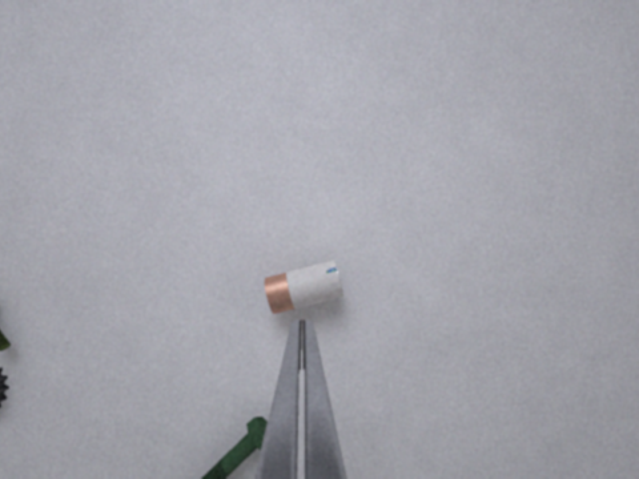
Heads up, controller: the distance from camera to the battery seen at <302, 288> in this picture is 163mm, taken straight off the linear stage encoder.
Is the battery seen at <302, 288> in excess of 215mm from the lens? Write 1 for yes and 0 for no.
0
